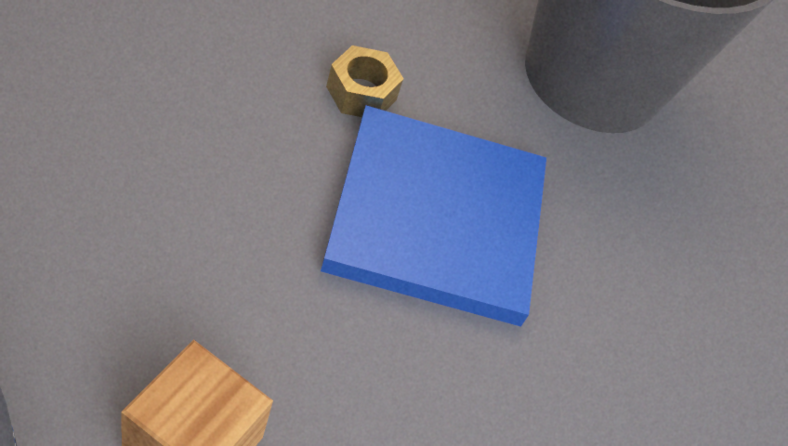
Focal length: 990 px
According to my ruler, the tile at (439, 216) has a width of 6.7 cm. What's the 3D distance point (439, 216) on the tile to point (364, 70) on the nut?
Around 6.9 cm
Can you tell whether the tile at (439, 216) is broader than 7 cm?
No
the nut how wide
Around 2.6 cm
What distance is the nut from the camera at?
Around 36.4 cm
